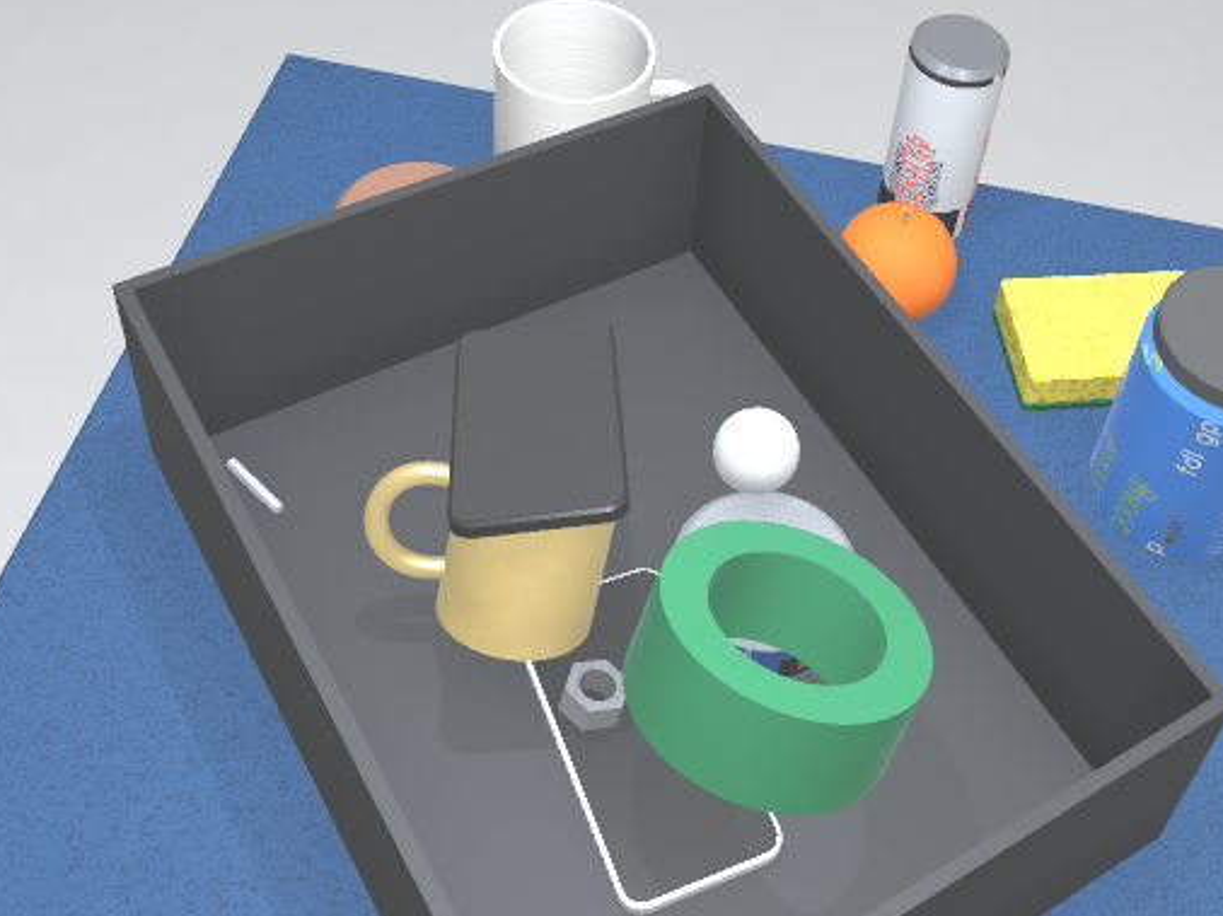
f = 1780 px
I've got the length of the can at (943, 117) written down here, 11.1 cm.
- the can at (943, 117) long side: 11.1 cm
